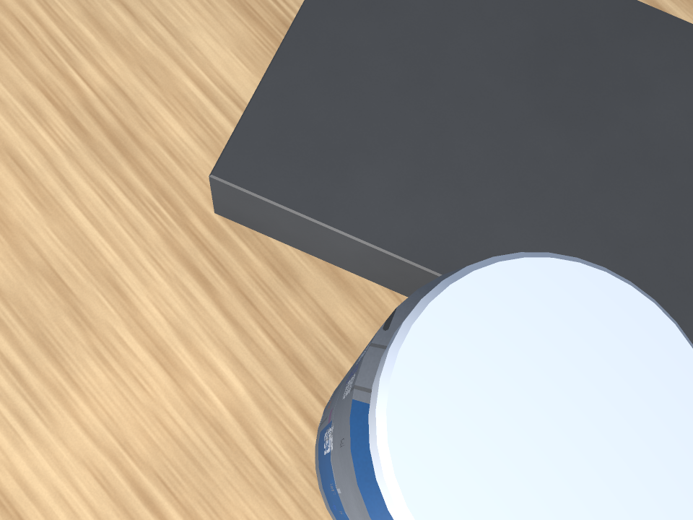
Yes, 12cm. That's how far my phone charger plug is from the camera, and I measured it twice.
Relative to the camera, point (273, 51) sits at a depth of 34.1cm.
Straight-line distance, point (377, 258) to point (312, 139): 5.4cm.
